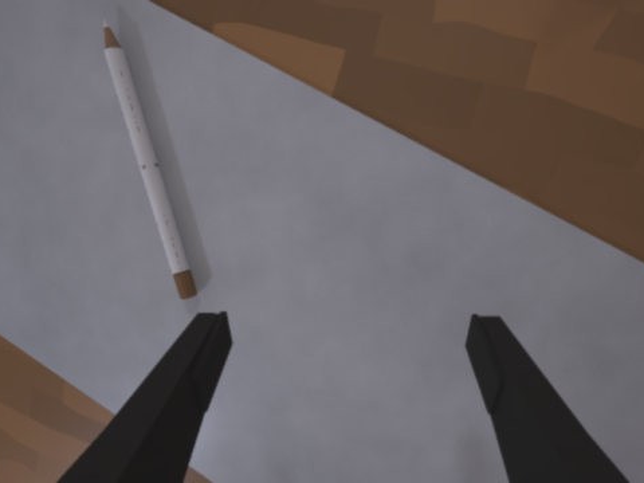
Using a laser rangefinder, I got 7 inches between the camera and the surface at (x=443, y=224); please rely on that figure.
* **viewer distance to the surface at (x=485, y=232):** 7 inches.
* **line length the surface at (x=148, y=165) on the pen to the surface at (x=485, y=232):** 7 inches.
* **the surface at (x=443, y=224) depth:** 7 inches.
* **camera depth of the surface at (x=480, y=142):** 7 inches.
